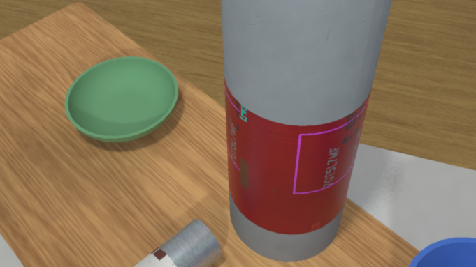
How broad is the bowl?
103mm
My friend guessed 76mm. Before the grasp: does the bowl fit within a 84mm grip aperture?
no
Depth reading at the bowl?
505mm
